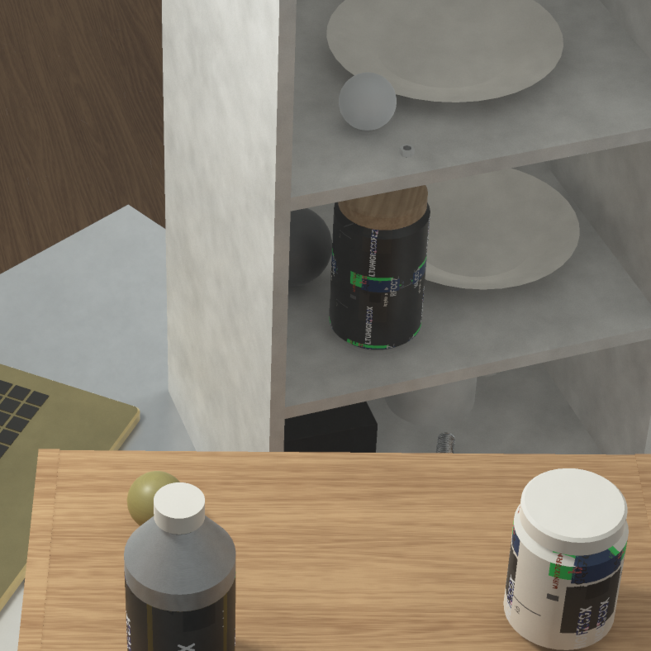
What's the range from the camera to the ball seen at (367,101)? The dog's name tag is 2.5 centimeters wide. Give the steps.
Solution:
Real size ≈ 4.2 cm
Endpoints: (339, 101), (396, 101)
Size in the image = 396 - 339 = 57 px
Focal length ≈ 2210 px
Depth = focal length × real size / size in the image = 2210 × 4.2 / 57 = 162.8 cm
